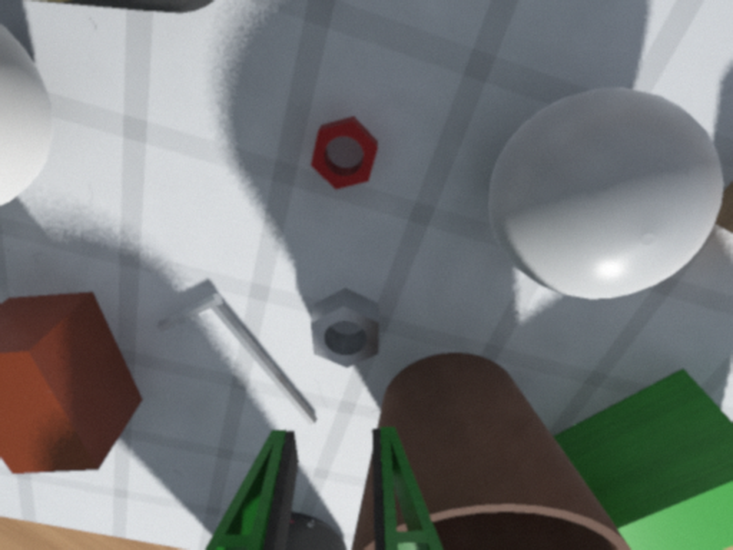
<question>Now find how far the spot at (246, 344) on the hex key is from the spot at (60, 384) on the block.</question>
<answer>I'd say 65 mm.</answer>
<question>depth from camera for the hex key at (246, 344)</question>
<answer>The depth is 180 mm.</answer>
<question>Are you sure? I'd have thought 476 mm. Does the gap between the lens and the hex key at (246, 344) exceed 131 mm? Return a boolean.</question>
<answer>true</answer>
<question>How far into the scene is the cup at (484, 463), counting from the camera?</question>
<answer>The depth is 126 mm.</answer>
